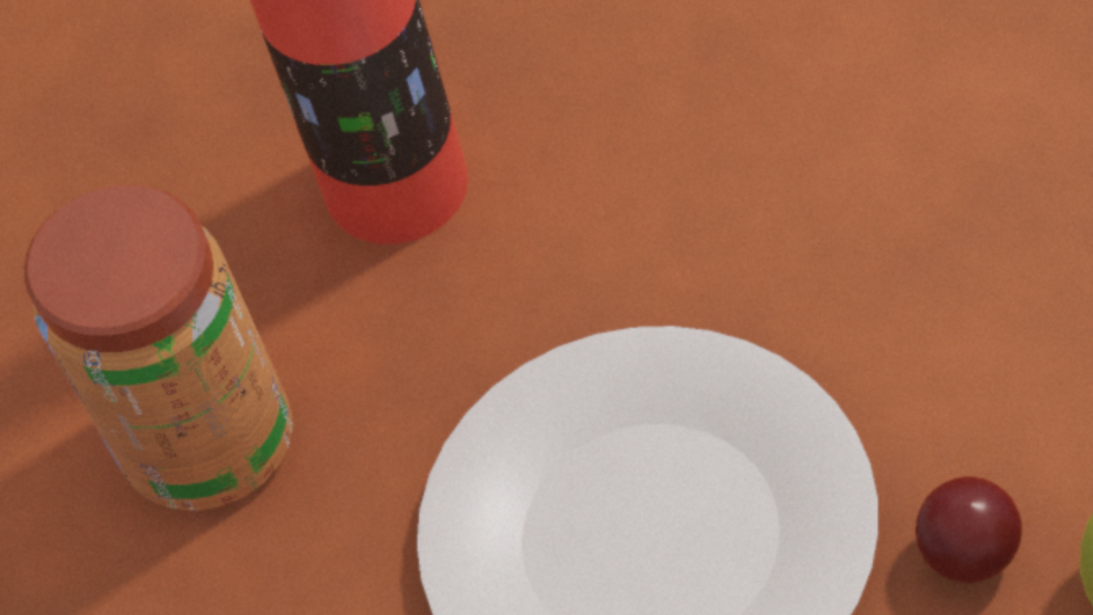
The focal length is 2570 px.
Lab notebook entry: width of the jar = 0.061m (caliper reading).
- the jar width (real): 0.061m
